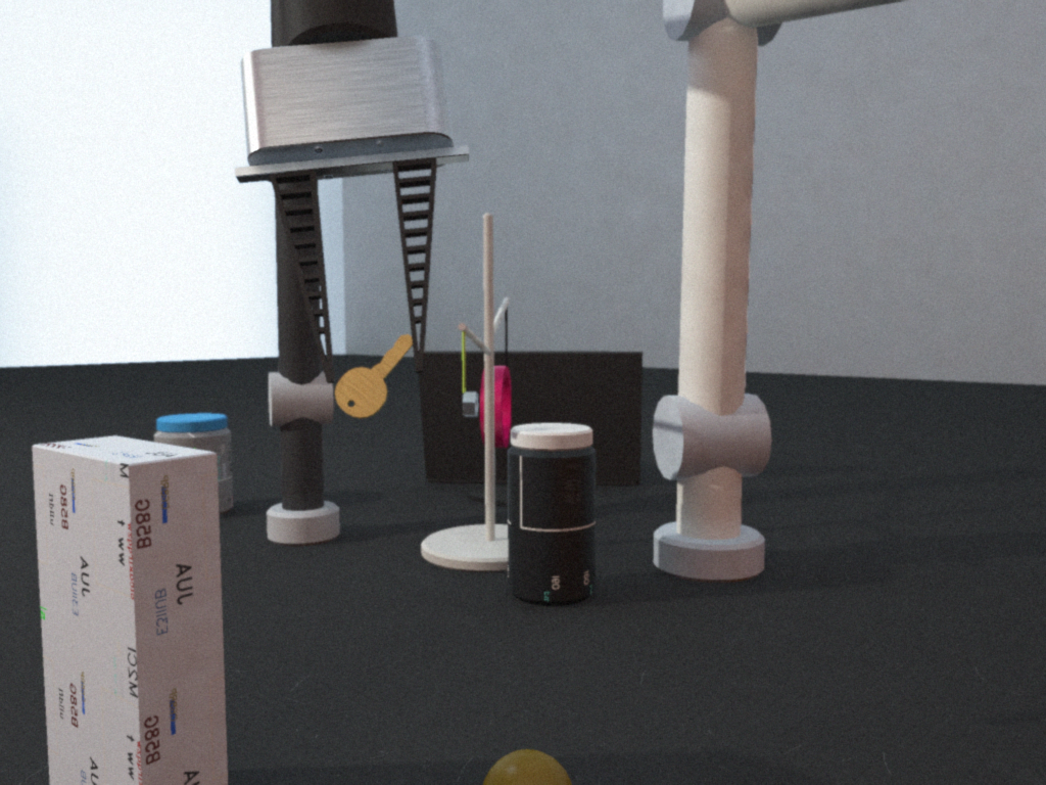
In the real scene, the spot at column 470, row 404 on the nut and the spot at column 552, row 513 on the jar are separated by 112 millimeters, point to point.
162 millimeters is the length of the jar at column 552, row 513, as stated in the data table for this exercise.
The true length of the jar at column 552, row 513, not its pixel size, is 162 millimeters.
